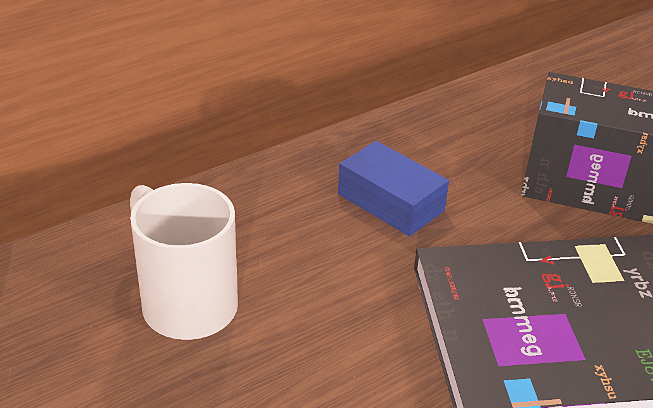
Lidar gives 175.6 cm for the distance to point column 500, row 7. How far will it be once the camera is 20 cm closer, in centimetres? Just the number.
155.6
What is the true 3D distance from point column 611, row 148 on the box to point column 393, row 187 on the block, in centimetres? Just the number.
23
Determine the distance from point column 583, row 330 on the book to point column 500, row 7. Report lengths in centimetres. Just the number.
103.7
